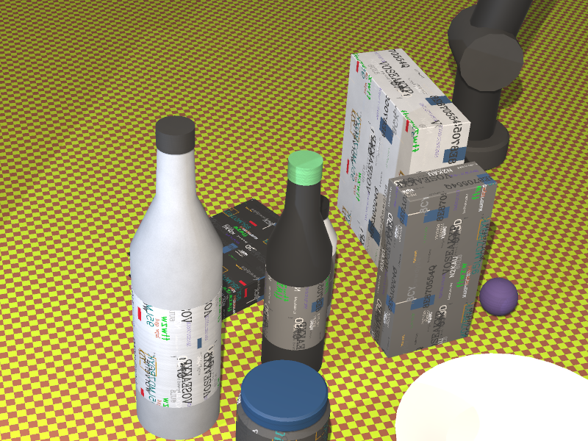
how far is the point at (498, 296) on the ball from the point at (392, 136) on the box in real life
0.197 meters.
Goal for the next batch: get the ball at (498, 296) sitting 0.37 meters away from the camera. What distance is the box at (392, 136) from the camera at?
1.092 meters.
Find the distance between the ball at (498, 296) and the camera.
1.103 meters.
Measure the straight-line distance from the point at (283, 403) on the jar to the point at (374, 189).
0.36 meters.
